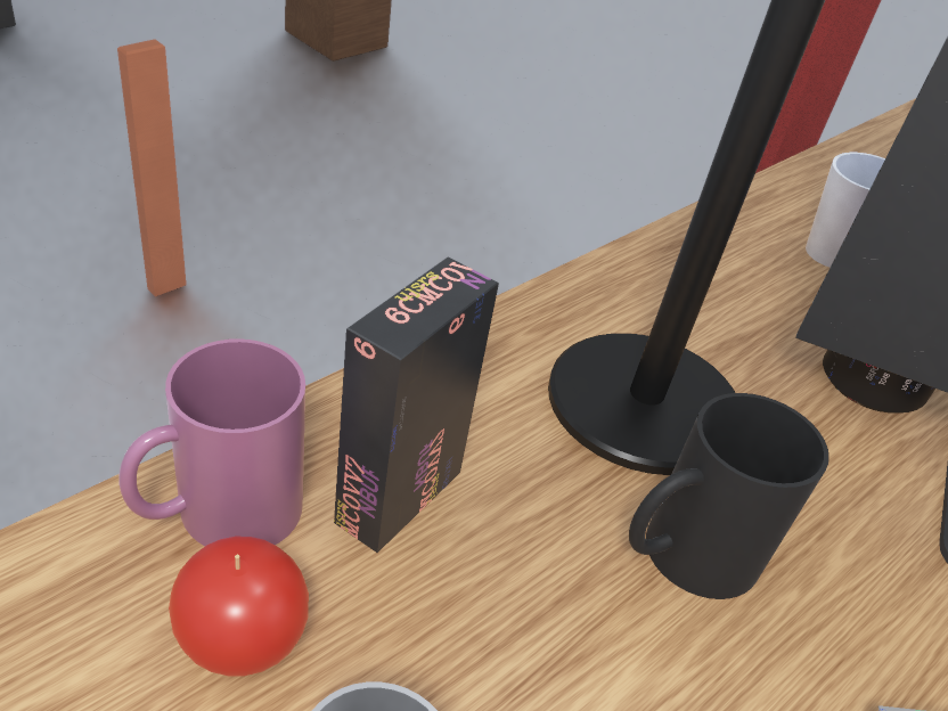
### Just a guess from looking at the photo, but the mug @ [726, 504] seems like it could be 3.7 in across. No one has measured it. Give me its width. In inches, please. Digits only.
2.9

